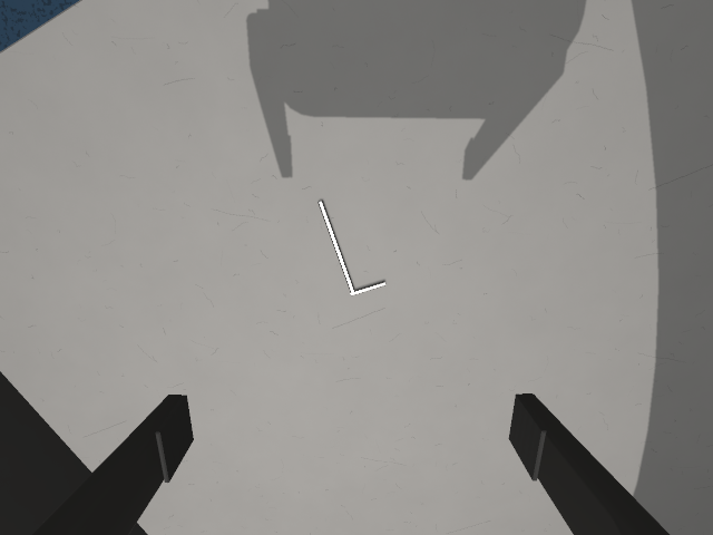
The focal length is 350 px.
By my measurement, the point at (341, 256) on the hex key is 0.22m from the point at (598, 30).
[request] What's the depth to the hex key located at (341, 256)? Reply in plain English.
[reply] The depth is 0.261m.
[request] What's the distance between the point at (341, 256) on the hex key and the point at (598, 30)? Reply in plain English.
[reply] Straight line: 0.22m.
